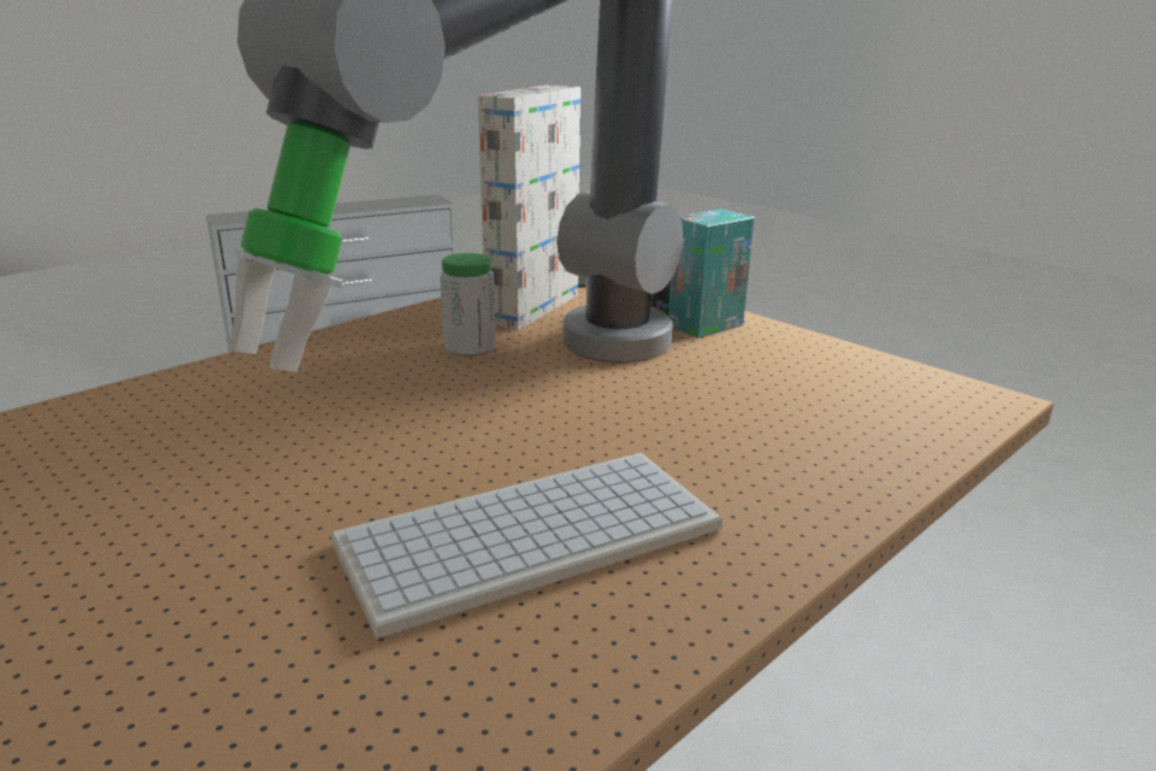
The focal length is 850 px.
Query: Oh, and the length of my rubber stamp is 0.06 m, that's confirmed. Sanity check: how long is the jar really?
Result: 0.128 m.
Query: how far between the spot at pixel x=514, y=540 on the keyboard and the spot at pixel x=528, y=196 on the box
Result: 0.569 m.
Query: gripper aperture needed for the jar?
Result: 0.064 m.
